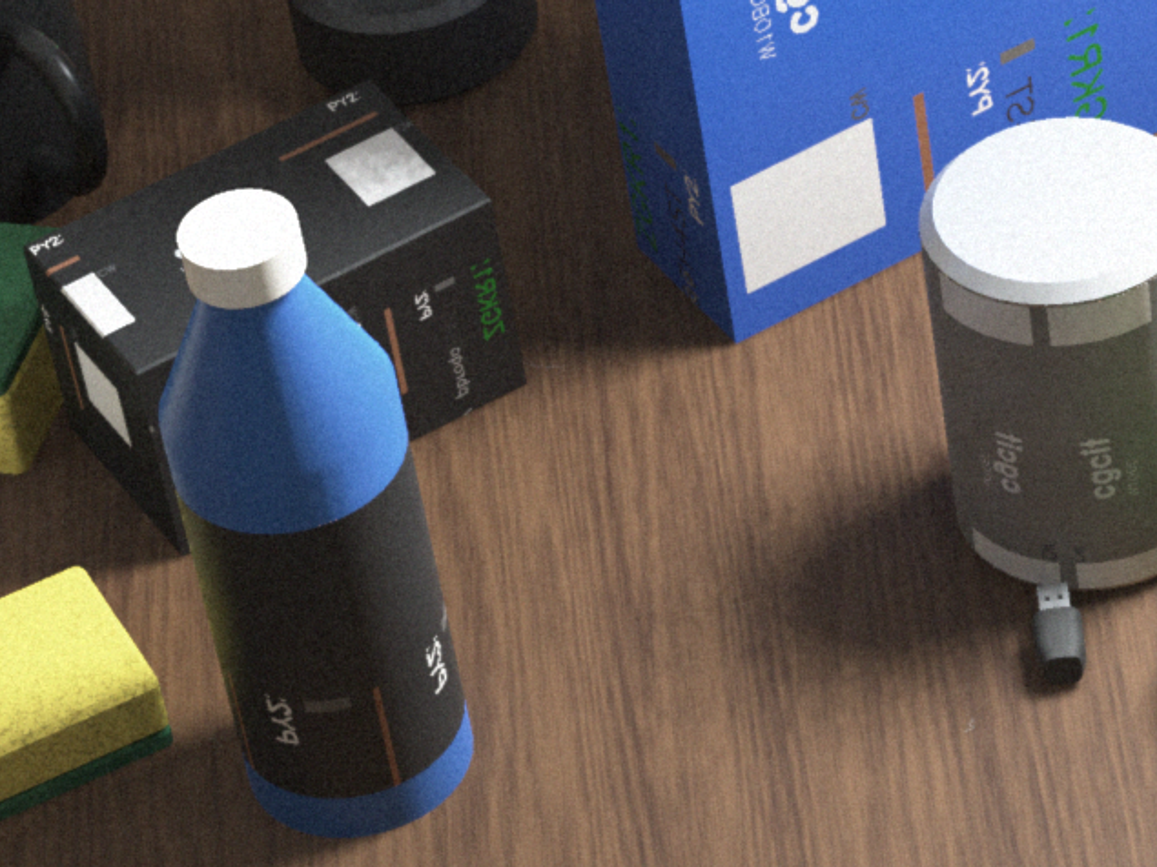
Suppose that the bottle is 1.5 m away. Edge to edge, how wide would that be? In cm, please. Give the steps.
Distance = 150.0 cm (as stated)
Opposite edges: (189, 540), (417, 485)
Size in pixels = sqrt((417 - 189)^2 + (540 - 485)^2) = 235 px
Focal length ≈ 5970 px
Physical size = distance * size in pixels / focal length = 150.0 * 235 / 5970 = 5.9 cm
